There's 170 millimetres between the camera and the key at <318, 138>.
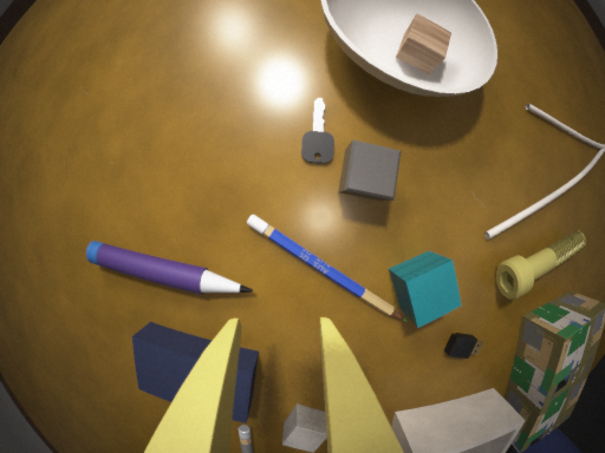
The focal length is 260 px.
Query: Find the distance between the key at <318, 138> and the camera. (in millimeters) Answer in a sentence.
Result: Measured from the camera, the key at <318, 138> is 170 millimetres away.
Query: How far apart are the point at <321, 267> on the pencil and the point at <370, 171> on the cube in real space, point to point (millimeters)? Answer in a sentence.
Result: Going straight from the point at <321, 267> on the pencil to the point at <370, 171> on the cube covers 70 millimetres.
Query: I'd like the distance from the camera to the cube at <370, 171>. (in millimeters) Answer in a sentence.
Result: The cube at <370, 171> has a depth from the camera of 145 millimetres.
